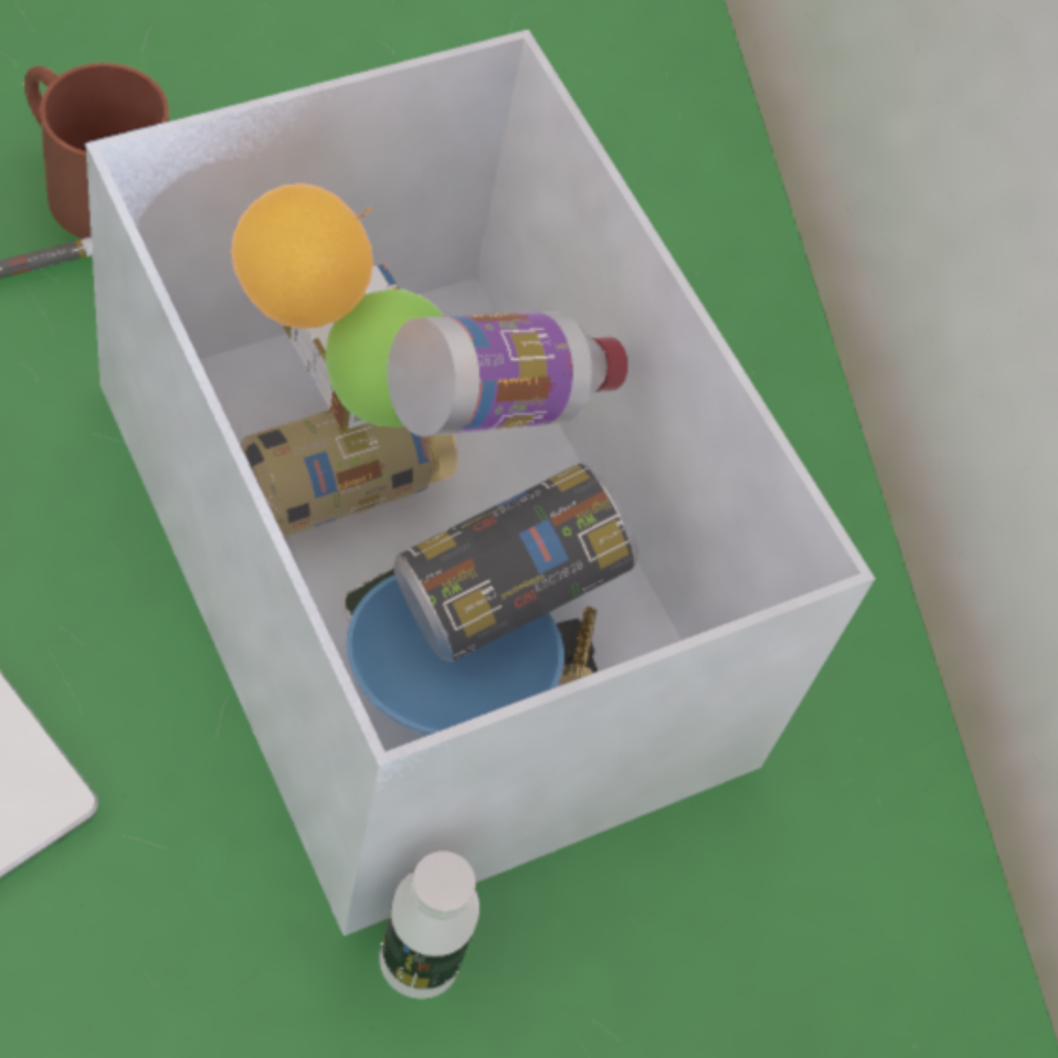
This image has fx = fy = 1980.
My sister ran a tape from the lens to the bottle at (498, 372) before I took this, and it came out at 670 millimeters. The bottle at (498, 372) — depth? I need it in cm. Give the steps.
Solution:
Distance from the camera = 67.0 cm (from the question)
No estimate is needed, so the answer is 67.0 cm.
